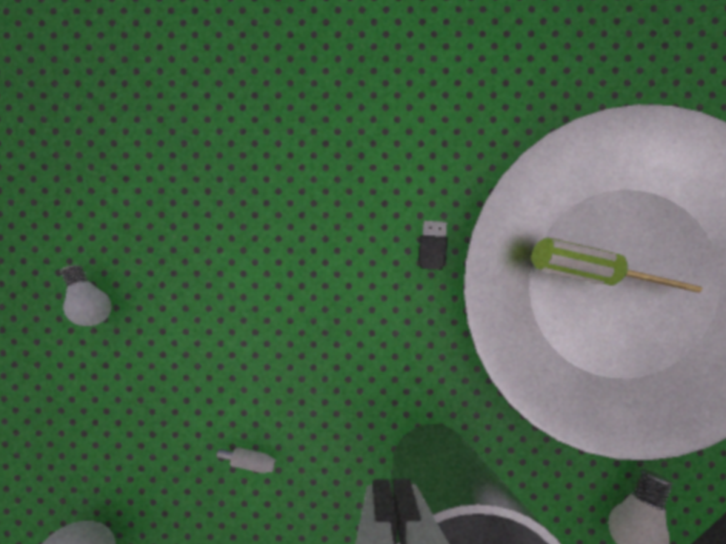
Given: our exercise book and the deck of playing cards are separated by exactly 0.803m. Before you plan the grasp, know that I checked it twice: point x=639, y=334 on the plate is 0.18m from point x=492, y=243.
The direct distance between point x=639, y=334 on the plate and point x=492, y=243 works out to 0.18m.
